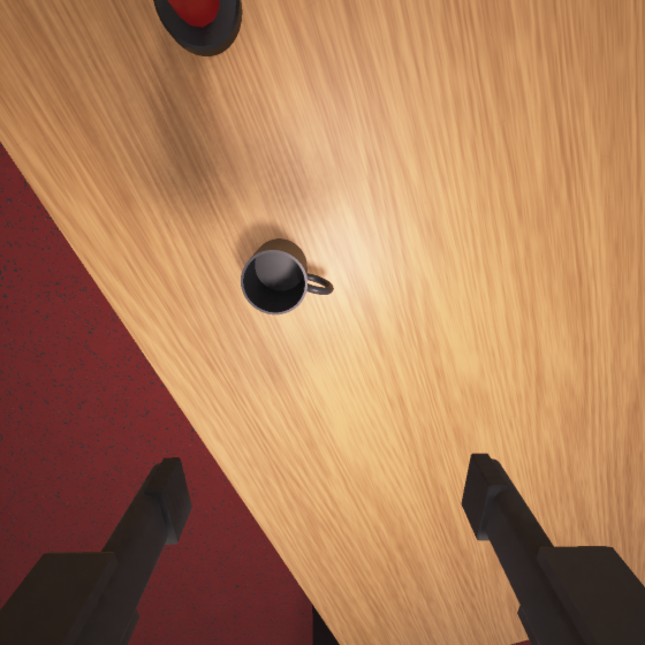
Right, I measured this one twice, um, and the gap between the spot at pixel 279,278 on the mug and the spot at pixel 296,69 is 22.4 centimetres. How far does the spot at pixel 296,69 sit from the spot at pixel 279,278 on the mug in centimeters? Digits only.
22.4
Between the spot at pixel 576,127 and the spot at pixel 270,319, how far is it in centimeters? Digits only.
43.1
